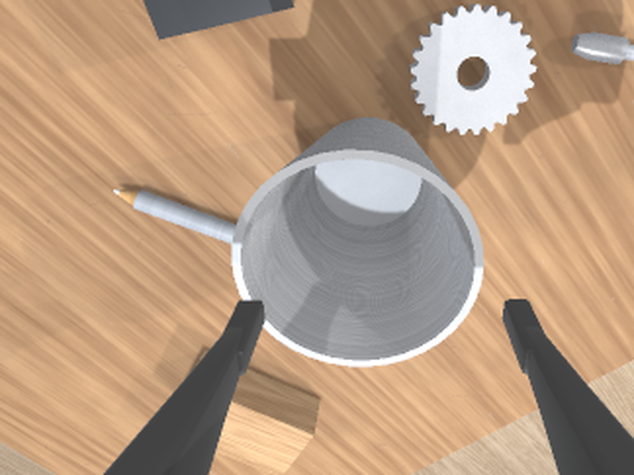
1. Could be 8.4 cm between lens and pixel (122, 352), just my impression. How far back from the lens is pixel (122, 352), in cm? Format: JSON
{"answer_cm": 32.4}
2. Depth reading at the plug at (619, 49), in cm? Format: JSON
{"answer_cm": 19.1}
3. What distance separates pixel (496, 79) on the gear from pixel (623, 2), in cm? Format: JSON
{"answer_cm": 6.4}
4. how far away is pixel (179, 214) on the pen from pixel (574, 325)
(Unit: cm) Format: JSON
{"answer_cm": 23.4}
